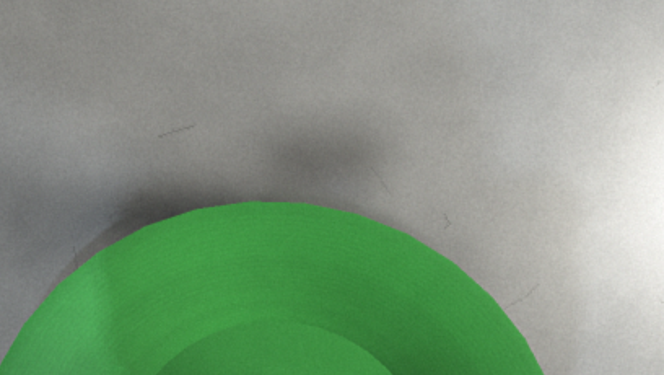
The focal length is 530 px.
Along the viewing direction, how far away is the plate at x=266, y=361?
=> Approximately 13.9 cm.
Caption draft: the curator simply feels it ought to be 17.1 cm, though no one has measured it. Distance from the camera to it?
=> Approximately 13.9 cm.
